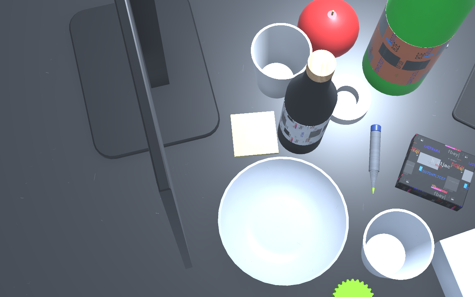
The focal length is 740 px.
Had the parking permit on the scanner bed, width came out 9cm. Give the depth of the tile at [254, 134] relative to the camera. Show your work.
Actual size ≈ 5.8 cm
Opposite edges: (232, 136), (276, 132)
Apparent size = √((276 - 232)² + (136 - 132)²) = 44 px
Depth = focal length · actual size / apparent size = 740 · 5.8 / 44 = 97.5 cm
